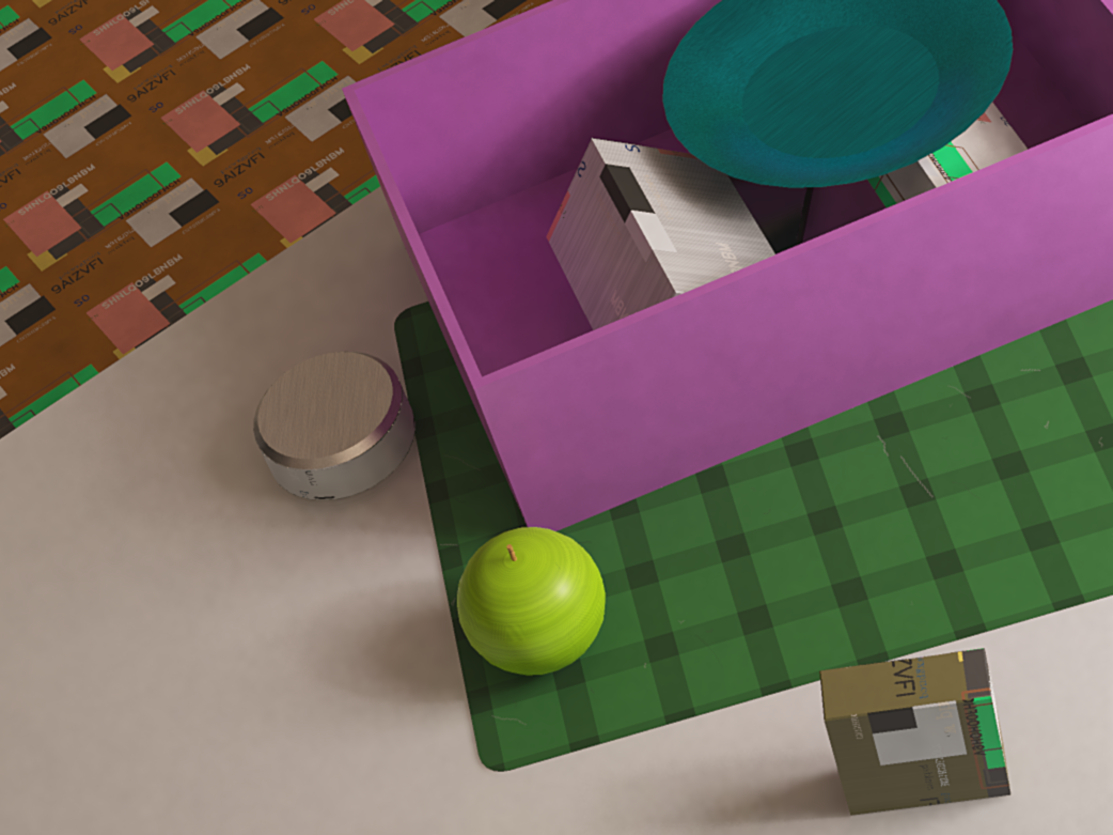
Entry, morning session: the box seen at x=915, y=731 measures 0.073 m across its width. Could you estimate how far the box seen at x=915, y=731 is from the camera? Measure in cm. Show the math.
Physical size = 7.3 cm (your figure)
Edges: (831, 744), (997, 721)
Size in pixels = sqrt((997 - 831)^2 + (744 - 721)^2) = 168 px
Focal length: about 2540 px
Distance = focal length * physical size / size in pixels = 2540 * 7.3 / 168 = 110.4 cm
